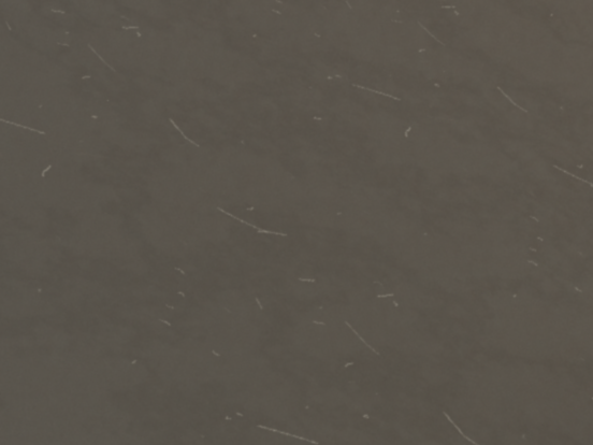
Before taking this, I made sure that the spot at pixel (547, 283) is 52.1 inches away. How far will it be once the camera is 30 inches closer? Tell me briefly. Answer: It works out to 22.1 inches.
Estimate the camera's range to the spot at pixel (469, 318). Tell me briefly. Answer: 49.9 inches from the camera.
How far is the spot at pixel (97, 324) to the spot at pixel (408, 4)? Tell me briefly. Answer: Straight line: 18.2 inches.
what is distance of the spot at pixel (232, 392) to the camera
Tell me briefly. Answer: The depth is 45.2 inches.
